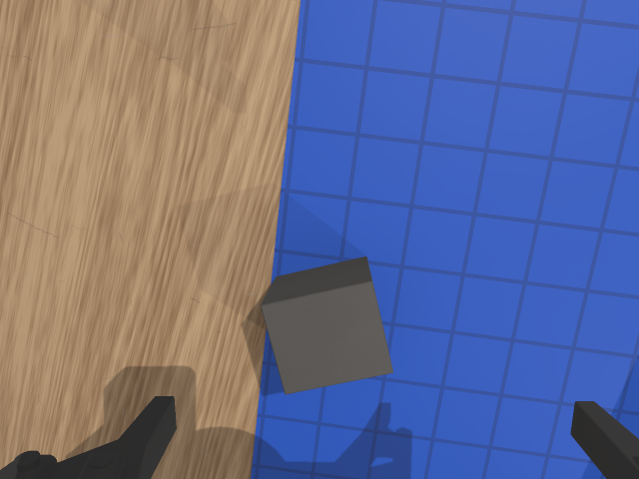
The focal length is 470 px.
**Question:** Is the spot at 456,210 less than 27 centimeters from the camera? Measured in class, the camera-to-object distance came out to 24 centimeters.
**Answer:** Yes.

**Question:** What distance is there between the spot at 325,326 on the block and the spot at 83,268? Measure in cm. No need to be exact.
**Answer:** 14 centimeters.

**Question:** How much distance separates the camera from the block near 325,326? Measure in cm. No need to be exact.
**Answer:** 20 centimeters.

